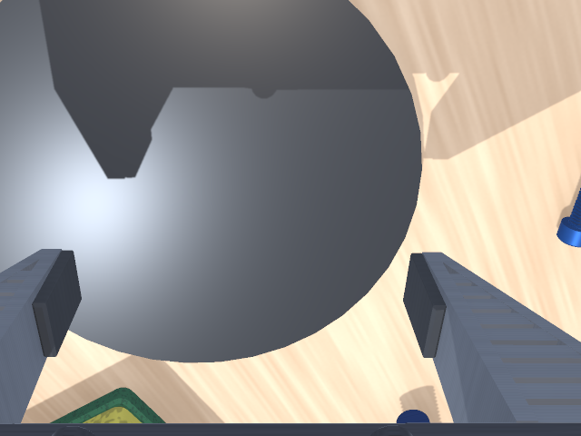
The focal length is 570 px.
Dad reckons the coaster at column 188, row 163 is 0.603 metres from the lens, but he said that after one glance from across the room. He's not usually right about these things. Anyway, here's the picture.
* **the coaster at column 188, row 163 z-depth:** 0.124 metres
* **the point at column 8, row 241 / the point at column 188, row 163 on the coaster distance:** 0.047 metres
